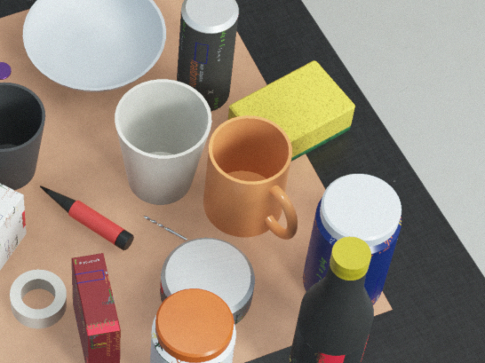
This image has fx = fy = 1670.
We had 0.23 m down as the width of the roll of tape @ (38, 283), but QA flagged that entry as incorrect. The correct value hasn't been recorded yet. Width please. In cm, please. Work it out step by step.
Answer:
Distance from the camera ≈ 151.8 cm
Endpoints: (10, 299), (66, 299)
Size in the image = 66 − 10 = 56 px
Physical size = distance from the camera × size in the image ÷ focal length = 151.8 × 56 ÷ 1670 = 5.1 cm
